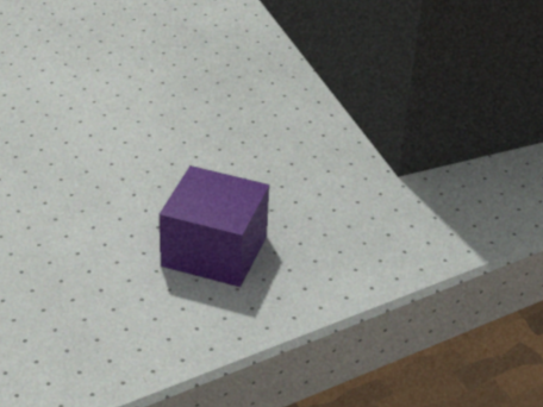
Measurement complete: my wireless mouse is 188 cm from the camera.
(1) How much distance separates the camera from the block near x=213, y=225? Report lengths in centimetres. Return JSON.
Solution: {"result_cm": 36.4}
